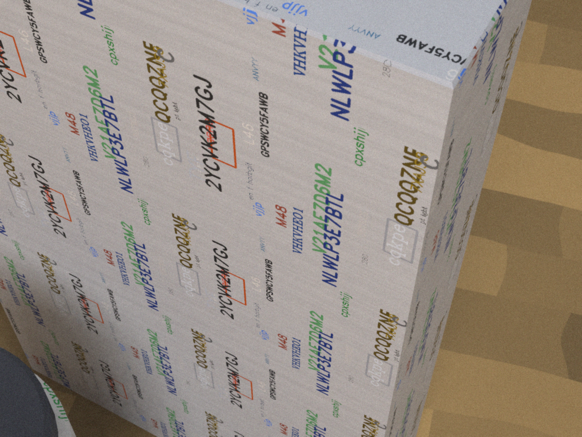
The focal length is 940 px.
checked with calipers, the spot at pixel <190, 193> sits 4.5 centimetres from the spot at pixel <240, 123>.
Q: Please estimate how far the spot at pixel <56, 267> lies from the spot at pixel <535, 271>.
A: 27.8 centimetres
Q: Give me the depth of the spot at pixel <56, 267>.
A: 37.2 centimetres
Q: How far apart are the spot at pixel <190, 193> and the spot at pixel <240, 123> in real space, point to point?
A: 4.5 centimetres
